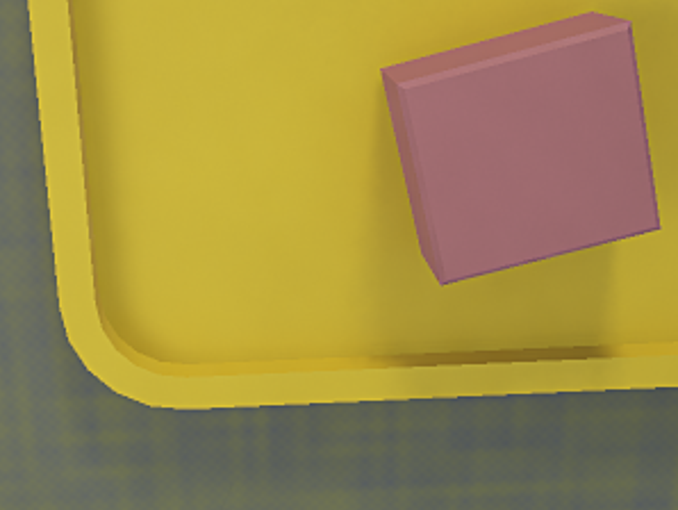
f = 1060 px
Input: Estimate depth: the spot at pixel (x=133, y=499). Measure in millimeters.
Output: Approximately 244 millimetres
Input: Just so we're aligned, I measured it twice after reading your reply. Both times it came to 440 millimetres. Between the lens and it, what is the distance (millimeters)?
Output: 440 millimetres
